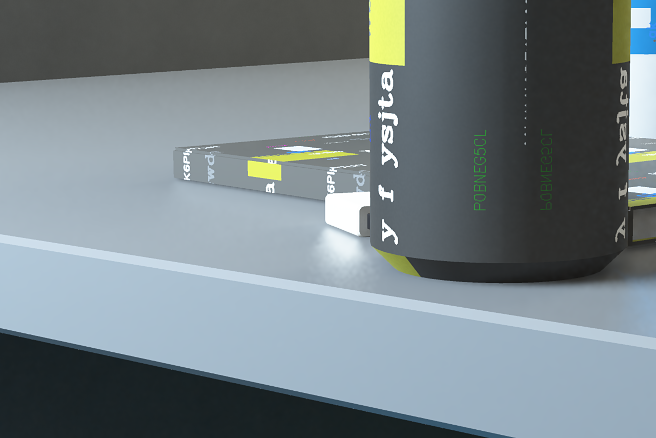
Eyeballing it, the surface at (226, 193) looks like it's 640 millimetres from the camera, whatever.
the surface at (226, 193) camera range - 657 millimetres.
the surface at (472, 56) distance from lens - 464 millimetres.
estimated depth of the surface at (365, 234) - 553 millimetres.
